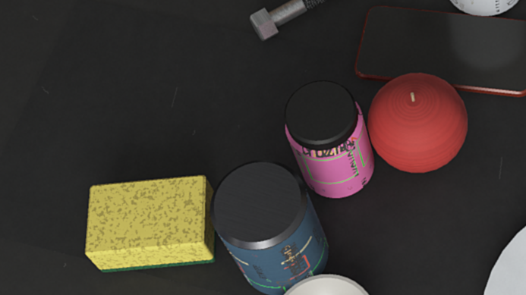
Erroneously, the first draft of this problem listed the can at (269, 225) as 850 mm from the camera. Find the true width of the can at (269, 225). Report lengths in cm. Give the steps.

Depth: about 85.8 cm
Opposite edges: (227, 249), (310, 202)
Apparent size = sqrt((310 - 227)^2 + (249 - 202)^2) = 95 px
Focal length: about 1150 px
Real size = depth * apparent size / focal length = 85.8 * 95 / 1150 = 7.1 cm
